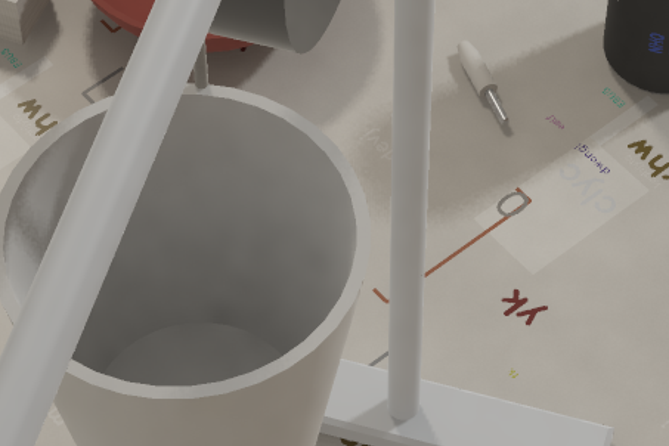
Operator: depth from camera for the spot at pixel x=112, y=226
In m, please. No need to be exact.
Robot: 0.51 m
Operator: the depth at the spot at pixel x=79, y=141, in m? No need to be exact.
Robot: 0.57 m
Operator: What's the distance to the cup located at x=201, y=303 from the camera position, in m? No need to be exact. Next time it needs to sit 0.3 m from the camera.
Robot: 0.62 m
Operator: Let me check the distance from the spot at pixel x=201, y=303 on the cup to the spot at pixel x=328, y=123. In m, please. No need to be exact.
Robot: 0.5 m
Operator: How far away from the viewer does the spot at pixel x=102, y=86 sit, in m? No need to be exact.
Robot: 1.13 m
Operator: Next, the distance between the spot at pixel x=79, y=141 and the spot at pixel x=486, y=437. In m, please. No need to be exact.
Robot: 0.47 m
